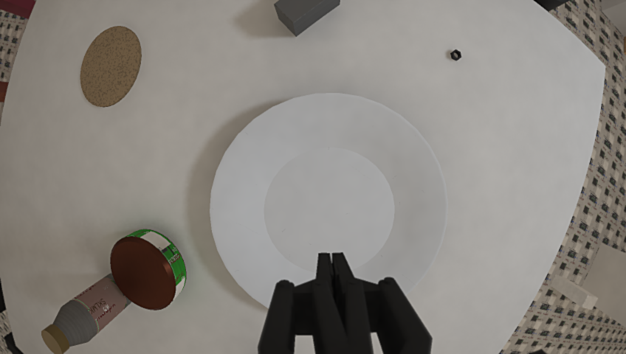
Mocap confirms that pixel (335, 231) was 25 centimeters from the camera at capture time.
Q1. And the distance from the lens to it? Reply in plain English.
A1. The range from the camera to pixel (335, 231) is 25 centimeters.

